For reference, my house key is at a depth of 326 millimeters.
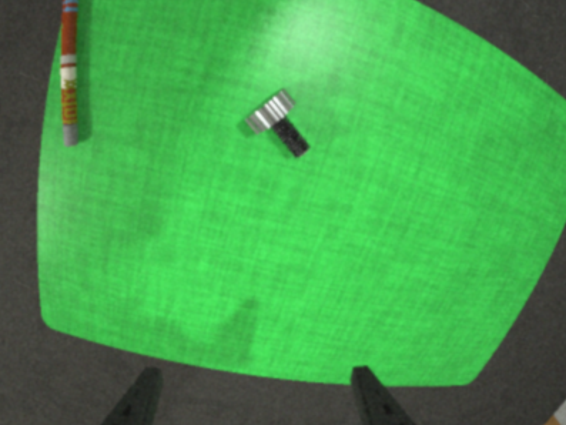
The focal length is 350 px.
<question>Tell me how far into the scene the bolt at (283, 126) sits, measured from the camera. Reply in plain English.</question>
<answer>I'd estimate 183 millimeters.</answer>
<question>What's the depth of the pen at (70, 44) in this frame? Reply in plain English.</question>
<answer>158 millimeters or so.</answer>
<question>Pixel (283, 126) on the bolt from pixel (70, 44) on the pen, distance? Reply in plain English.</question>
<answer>My estimate is 134 millimeters.</answer>
